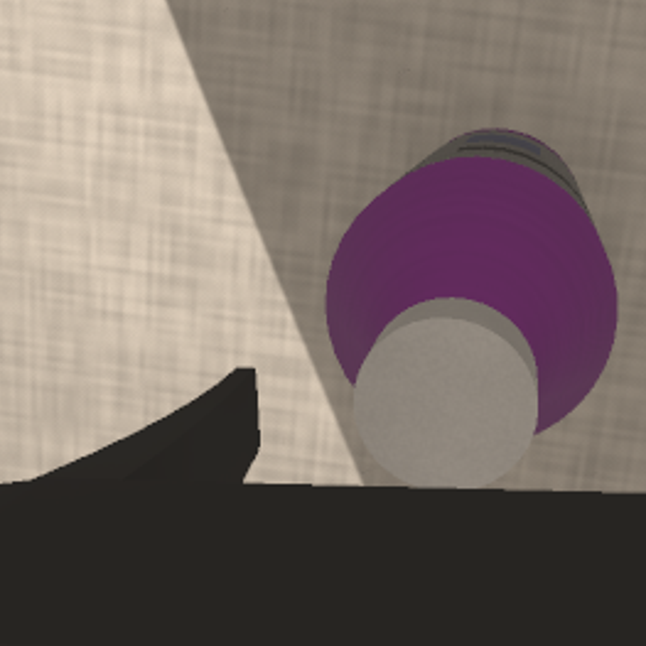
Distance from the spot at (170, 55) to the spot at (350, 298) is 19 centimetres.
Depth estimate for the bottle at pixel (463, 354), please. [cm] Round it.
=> 14 centimetres
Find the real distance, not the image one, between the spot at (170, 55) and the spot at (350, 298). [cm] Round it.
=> 19 centimetres
